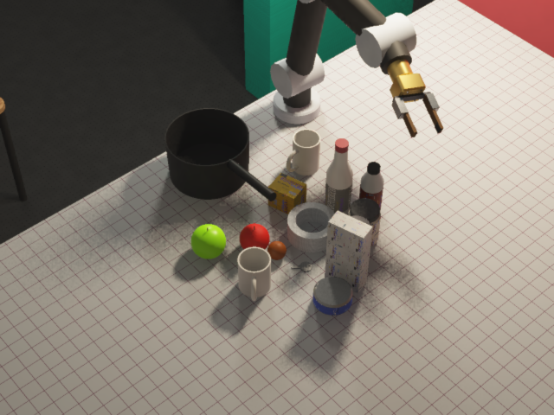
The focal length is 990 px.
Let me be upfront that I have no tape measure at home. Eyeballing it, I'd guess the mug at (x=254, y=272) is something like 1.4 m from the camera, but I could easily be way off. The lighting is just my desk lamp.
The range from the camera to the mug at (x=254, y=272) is 2.1 m.
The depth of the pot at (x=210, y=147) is 2.5 m.
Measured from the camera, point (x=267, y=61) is 3.8 m away.
